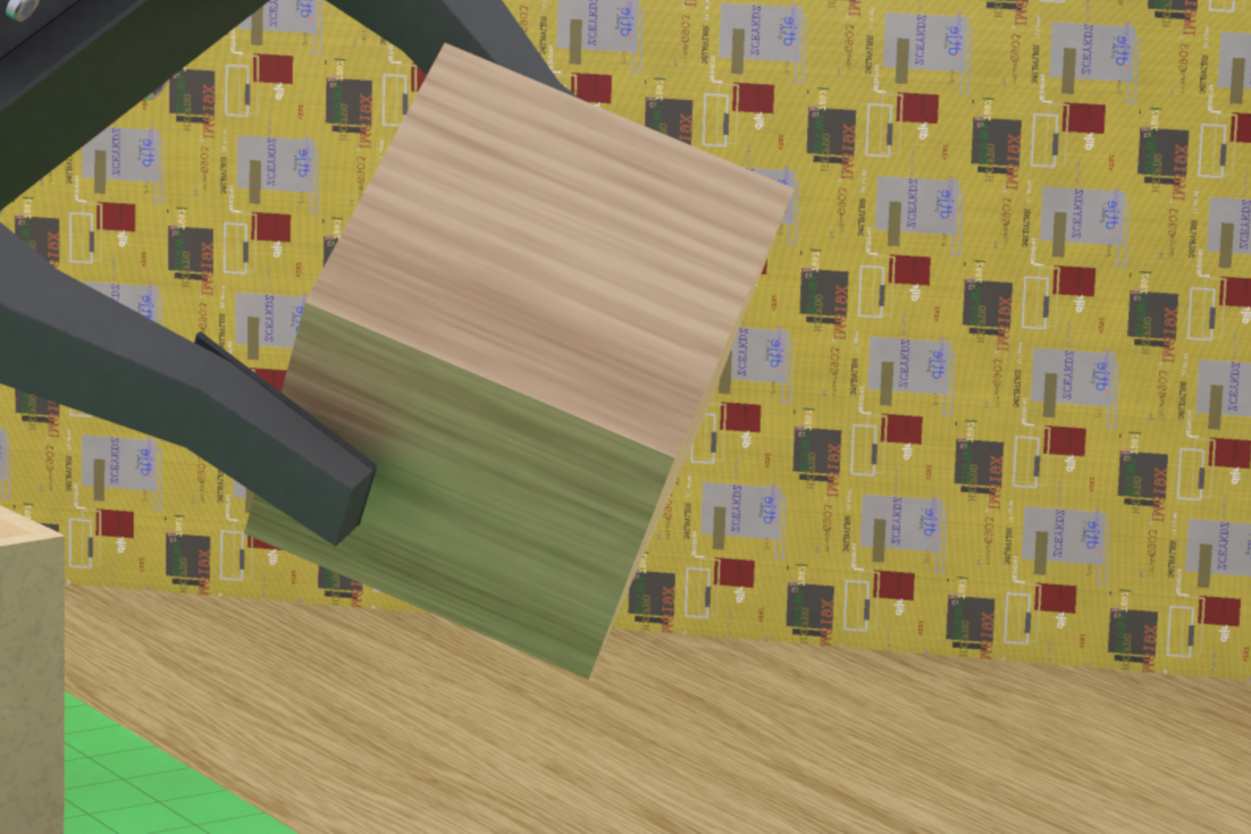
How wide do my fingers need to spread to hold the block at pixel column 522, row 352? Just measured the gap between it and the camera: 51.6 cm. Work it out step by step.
Distance from the camera = 51.6 cm (your figure)
Edges: (319, 276), (695, 435)
Size in the image = √((695 − 319)² + (435 − 276)²) = 408 px
Focal length ≈ 4290 px
Real size = distance from the camera × size in the image ÷ focal length = 51.6 × 408 ÷ 4290 = 4.9 cm
